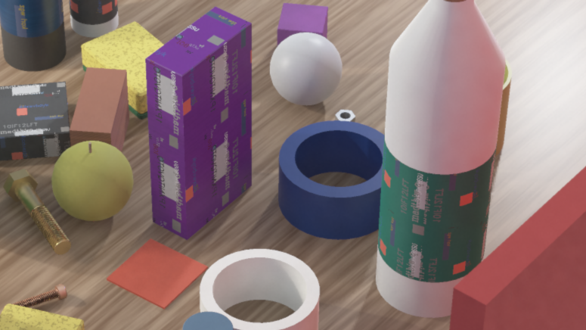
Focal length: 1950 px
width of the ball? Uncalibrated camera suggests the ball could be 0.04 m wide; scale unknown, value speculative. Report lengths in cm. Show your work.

Distance from the camera ≈ 177.2 cm
Edges: (270, 68), (341, 68)
Apparent span = 341 - 270 = 71 px
True span = distance from the camera · apparent span / focal length = 177.2 · 71 / 1950 = 6.5 cm
